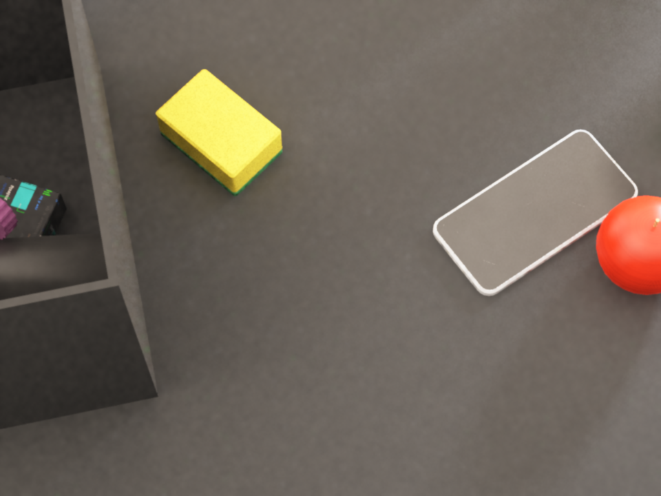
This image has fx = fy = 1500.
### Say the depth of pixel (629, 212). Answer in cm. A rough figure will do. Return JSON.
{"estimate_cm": 114}

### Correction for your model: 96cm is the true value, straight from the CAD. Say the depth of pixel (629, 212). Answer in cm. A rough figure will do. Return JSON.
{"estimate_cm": 96}

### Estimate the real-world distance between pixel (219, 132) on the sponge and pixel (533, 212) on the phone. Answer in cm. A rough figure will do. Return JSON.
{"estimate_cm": 22}

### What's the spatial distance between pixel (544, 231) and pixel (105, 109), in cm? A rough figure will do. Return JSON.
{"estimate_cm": 31}

